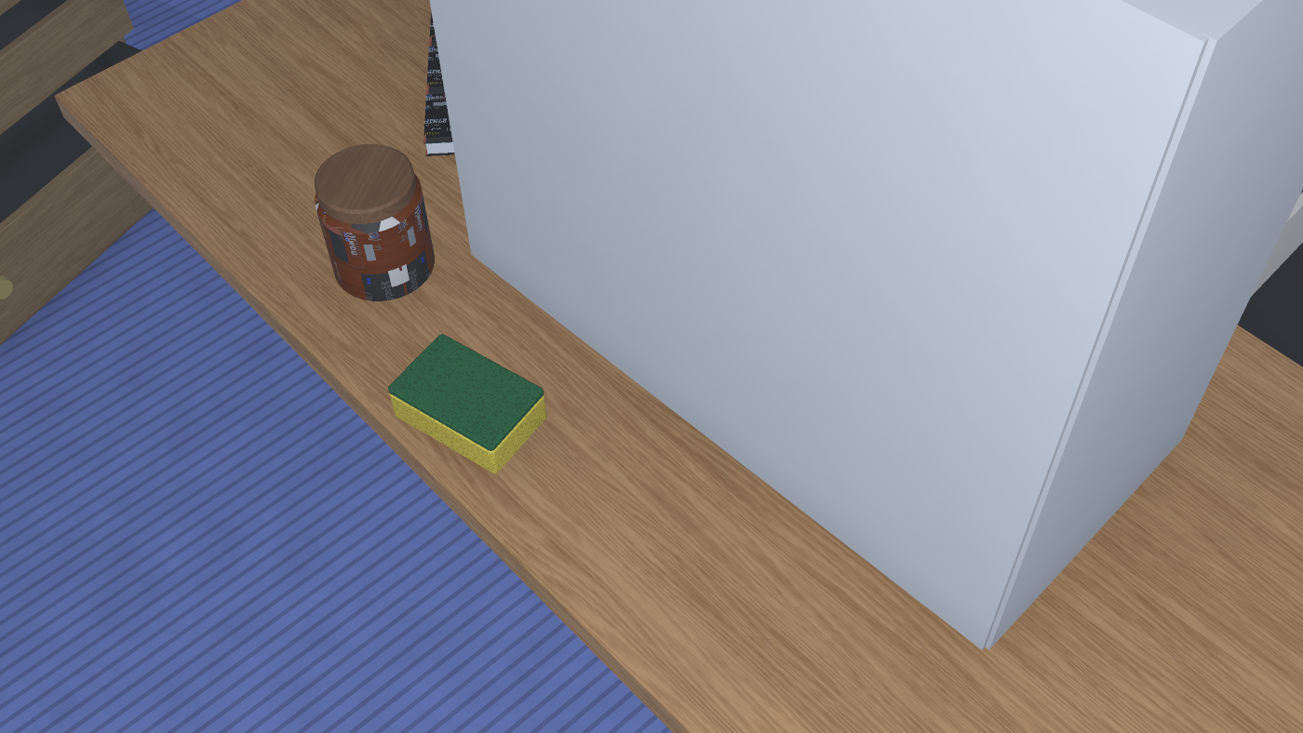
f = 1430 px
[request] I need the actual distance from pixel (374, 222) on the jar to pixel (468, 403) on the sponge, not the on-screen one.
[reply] Roughly 15.9 centimeters
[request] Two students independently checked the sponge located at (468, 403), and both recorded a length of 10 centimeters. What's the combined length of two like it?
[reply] 20 centimeters
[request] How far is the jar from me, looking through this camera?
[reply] Roughly 103.1 centimeters
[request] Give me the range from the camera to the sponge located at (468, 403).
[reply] Roughly 99.3 centimeters
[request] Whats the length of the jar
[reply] Roughly 11.7 centimeters
